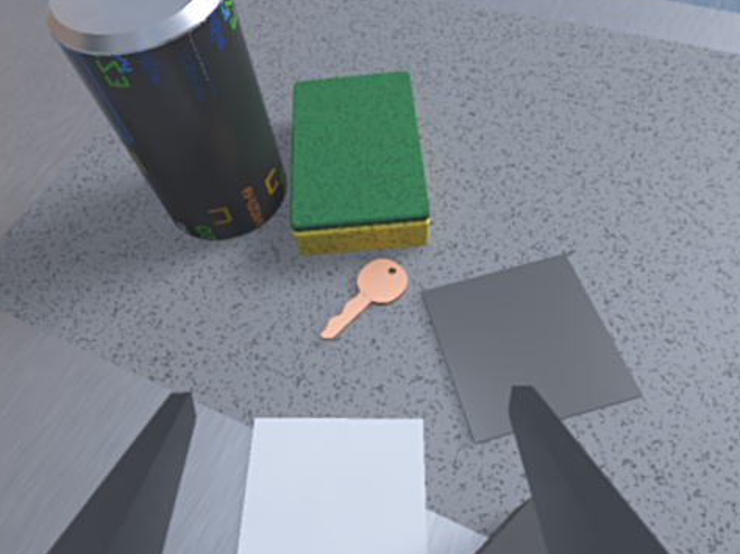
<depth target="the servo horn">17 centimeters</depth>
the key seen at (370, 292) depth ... 25.3 centimeters.
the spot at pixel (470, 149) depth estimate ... 29.8 centimeters.
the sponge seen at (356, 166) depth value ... 26.1 centimeters.
